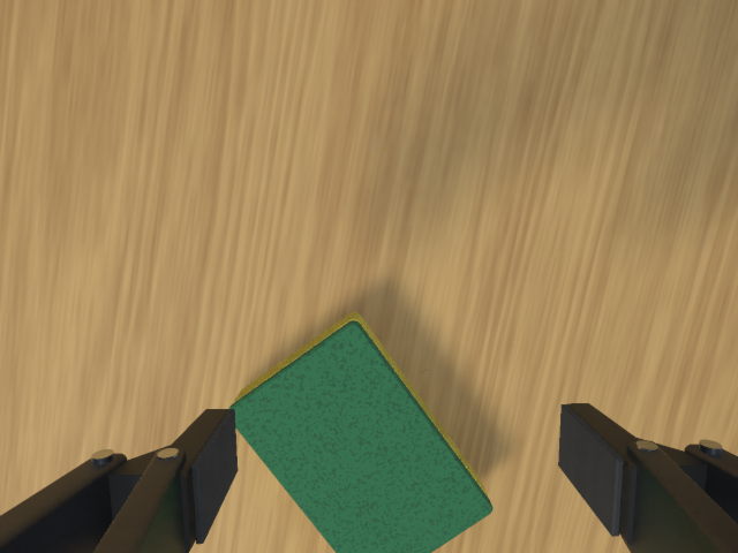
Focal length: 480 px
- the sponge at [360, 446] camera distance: 21.3 centimeters.
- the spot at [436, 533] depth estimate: 21.9 centimeters.
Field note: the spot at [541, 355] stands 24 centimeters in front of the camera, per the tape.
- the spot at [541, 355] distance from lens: 24 centimeters.
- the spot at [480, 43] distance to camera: 22 centimeters.
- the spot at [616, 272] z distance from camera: 23.5 centimeters.
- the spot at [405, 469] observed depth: 21.9 centimeters.
